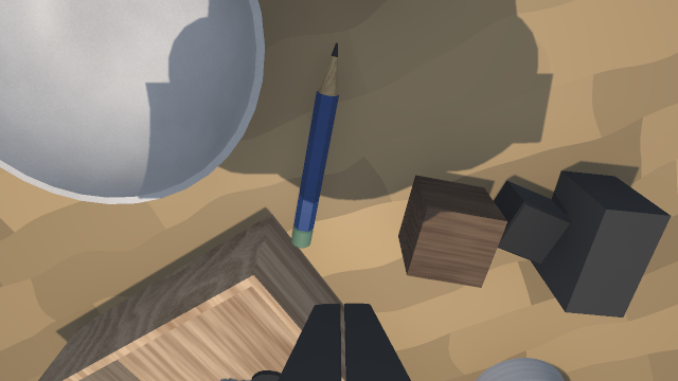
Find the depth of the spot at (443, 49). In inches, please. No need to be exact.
8
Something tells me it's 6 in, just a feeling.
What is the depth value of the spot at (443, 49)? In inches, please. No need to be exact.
8
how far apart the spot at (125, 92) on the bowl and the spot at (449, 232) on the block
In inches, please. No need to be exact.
6
